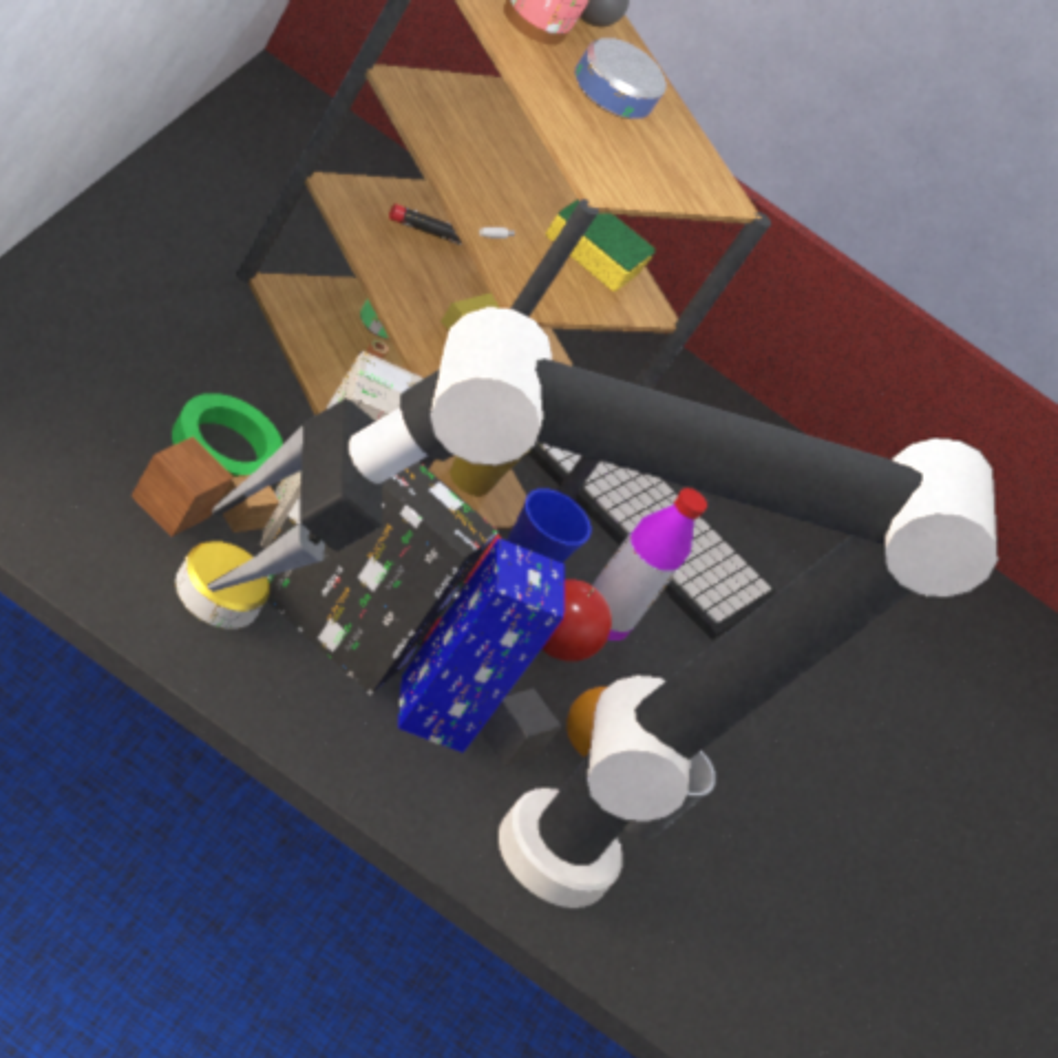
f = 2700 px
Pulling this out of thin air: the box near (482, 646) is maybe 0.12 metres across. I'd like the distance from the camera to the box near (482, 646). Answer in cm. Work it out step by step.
True size ≈ 9.1 cm
Edge pixels: (443, 620), (521, 674)
Apparent size = √((521 - 443)² + (674 - 620)²) = 95 px
Depth = focal length · true size / apparent size = 2700 · 9.1 / 95 = 258.6 cm
